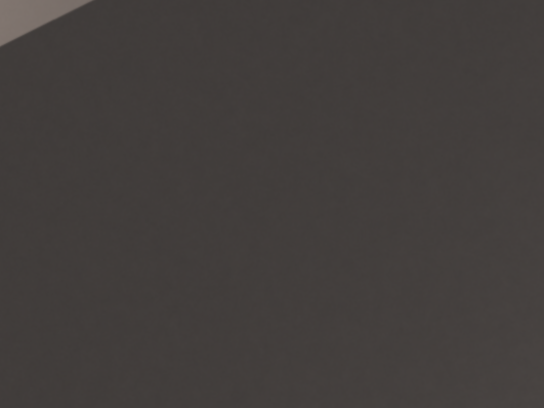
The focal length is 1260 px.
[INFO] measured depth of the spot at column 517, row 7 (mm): 488
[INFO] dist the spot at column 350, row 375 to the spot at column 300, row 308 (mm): 83
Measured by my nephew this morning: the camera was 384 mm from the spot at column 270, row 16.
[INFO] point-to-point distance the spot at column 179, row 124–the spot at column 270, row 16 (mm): 43
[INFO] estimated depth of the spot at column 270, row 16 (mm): 384
